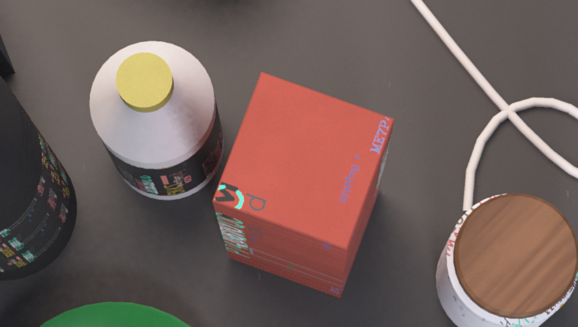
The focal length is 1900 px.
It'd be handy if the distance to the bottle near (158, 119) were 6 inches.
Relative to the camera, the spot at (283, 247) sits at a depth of 41 inches.
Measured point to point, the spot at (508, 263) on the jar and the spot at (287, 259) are 5 inches apart.
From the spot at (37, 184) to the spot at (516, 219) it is 10 inches.
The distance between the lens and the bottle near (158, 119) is 40 inches.
